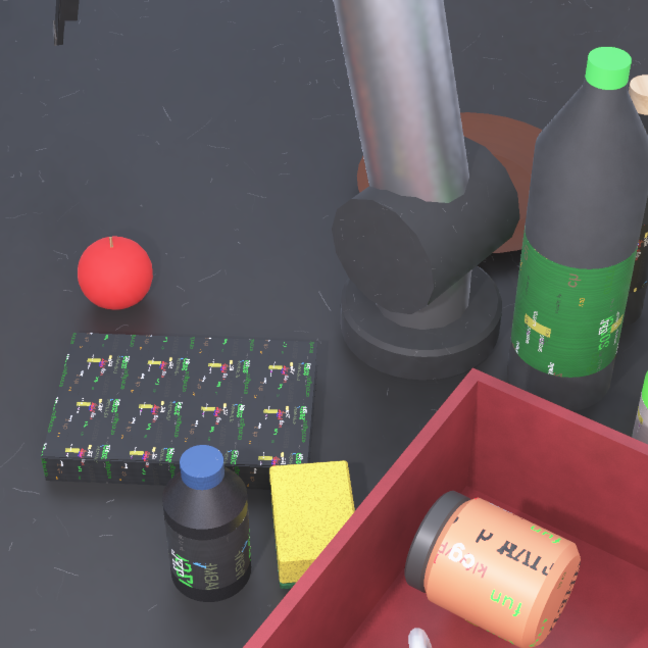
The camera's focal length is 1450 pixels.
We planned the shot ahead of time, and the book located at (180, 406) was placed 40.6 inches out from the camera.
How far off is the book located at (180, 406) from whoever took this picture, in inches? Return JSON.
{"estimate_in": 40.6}
